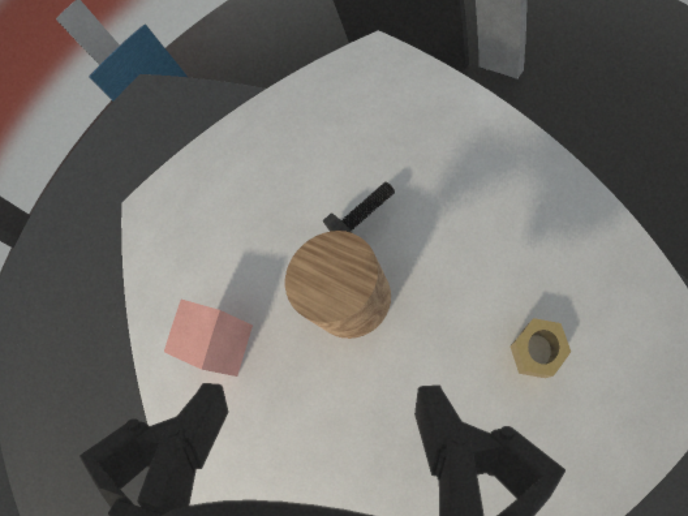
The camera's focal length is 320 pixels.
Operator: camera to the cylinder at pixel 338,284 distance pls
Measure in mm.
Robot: about 181 millimeters
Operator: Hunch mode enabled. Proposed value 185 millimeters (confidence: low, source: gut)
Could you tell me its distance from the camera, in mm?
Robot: about 181 millimeters
